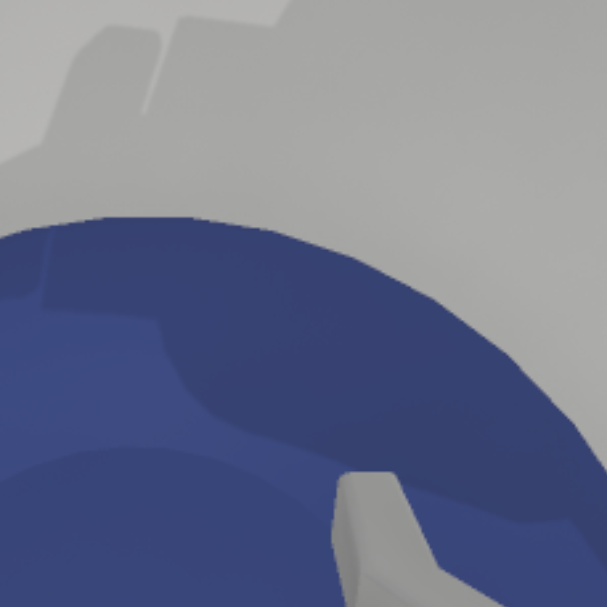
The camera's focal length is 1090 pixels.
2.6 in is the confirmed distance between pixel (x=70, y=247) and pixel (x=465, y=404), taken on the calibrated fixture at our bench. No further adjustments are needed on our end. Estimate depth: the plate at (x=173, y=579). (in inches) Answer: 6.5 in
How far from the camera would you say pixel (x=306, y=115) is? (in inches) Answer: 8.1 in
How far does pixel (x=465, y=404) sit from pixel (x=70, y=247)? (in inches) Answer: 2.6 in
